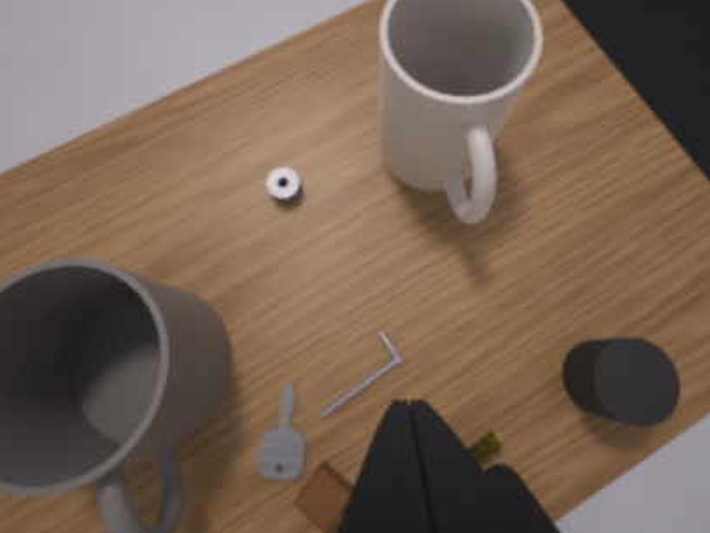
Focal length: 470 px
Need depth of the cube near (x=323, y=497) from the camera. approximately 23.7 centimeters
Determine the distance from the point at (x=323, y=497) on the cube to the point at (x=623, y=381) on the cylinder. approximately 15.3 centimeters
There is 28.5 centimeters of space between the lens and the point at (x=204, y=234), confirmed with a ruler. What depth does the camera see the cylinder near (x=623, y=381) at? approximately 22.1 centimeters
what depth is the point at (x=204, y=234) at 28.5 centimeters
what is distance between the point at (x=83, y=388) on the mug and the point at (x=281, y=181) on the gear approximately 15.6 centimeters
